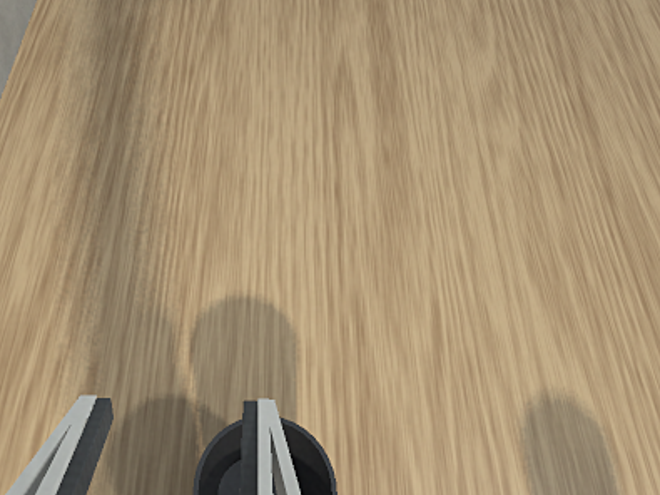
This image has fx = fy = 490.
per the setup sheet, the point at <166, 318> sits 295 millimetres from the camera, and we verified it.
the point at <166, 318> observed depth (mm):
295
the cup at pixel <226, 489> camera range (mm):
252
